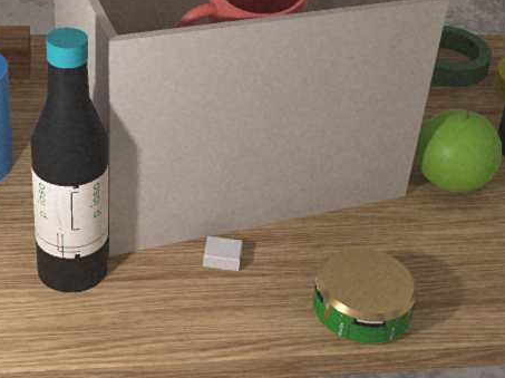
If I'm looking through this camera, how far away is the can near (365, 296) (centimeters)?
80.2 centimetres
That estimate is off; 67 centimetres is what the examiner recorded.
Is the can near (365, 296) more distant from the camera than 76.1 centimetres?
no
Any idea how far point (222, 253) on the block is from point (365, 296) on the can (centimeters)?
11.2 centimetres
